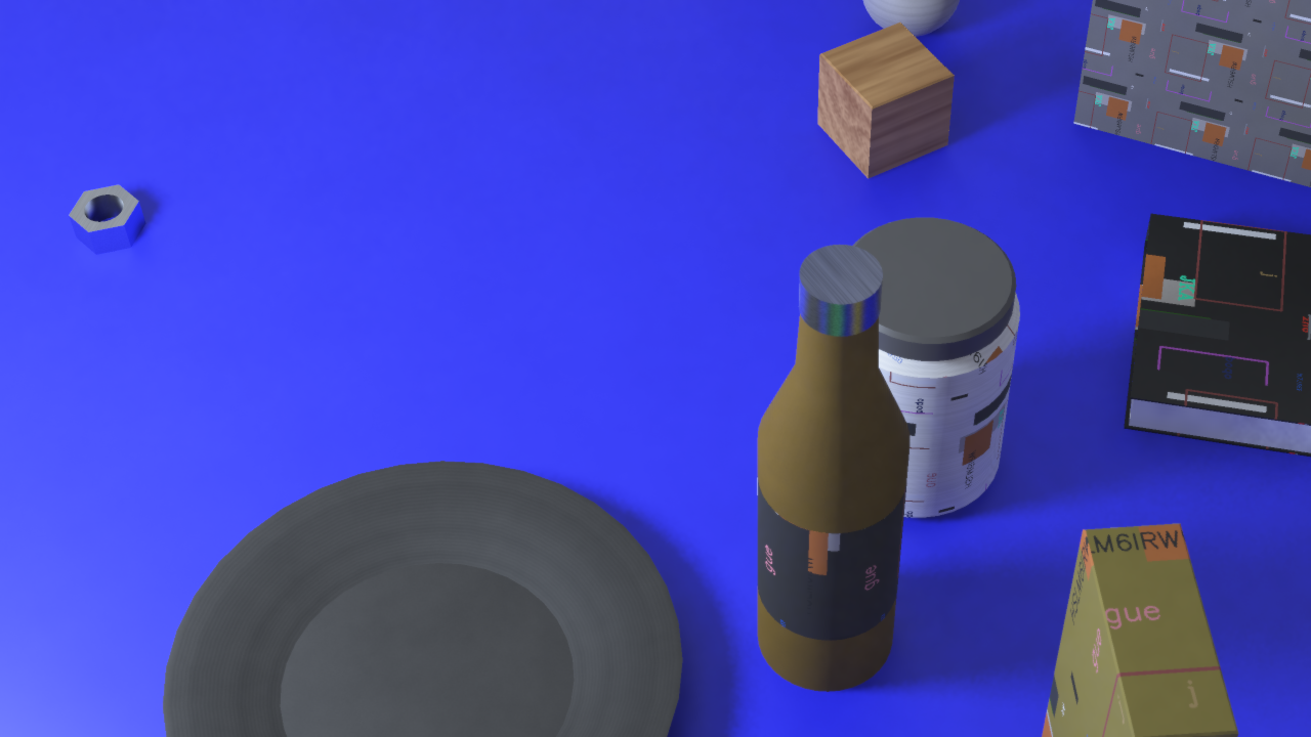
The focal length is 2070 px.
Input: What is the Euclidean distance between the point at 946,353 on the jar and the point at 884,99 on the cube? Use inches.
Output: 9.5 in
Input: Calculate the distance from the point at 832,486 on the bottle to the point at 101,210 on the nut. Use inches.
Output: 19.5 in
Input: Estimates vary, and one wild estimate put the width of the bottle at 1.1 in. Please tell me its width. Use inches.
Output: 2.3 in
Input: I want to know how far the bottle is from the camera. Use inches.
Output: 31.2 in
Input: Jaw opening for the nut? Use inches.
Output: 1.4 in
